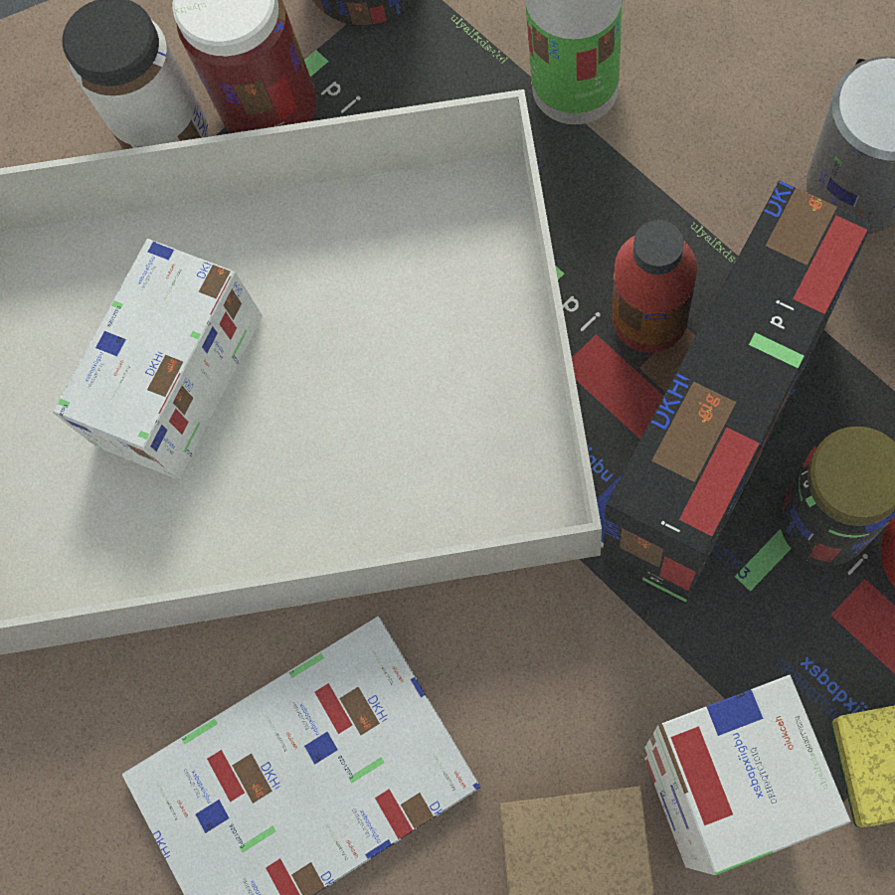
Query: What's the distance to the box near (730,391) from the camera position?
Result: 28.5 in
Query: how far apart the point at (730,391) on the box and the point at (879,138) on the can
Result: 8.3 in
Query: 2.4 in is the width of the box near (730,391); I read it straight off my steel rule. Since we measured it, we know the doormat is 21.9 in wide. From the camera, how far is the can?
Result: 31.9 in
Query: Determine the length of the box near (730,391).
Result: 10 in
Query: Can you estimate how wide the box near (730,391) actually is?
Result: 2.4 in
